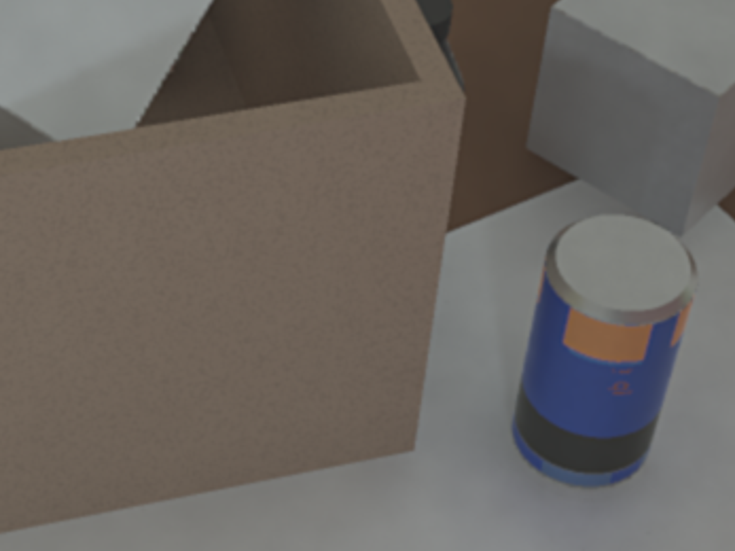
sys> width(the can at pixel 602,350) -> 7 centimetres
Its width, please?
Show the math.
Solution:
Physical span ≈ 7.0 cm (as stated)
There's nothing to calculate: the width is 7.0 cm.
